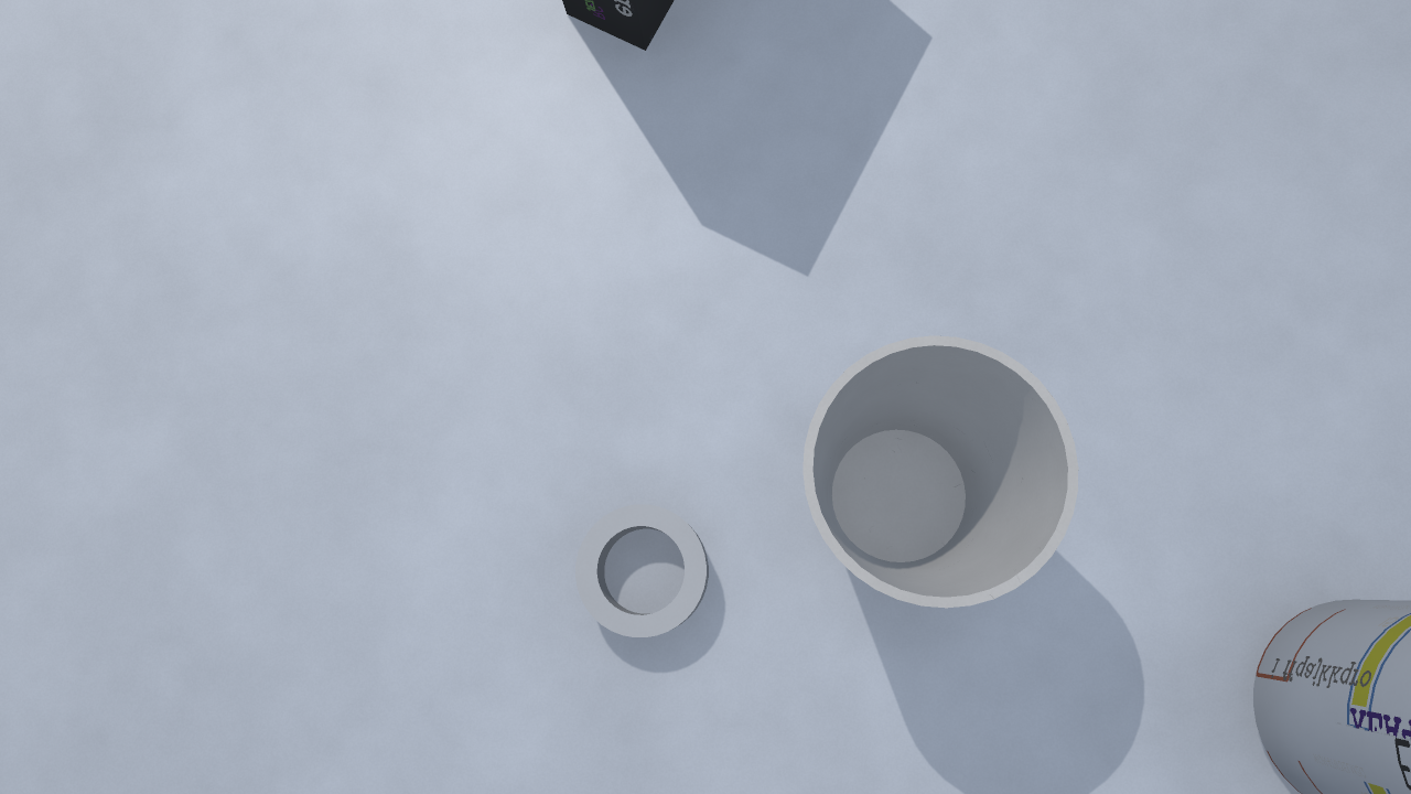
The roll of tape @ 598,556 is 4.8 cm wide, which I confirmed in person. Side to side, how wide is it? 4.8 cm
